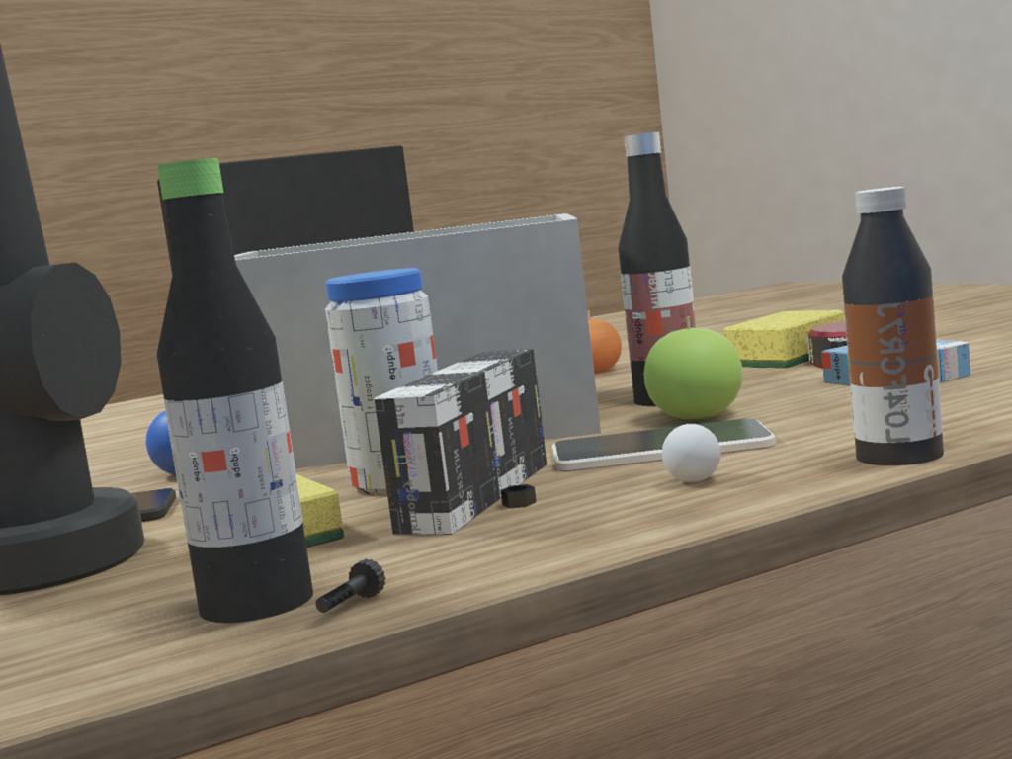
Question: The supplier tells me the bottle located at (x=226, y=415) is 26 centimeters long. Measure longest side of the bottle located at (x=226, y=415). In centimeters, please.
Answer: 26 centimeters

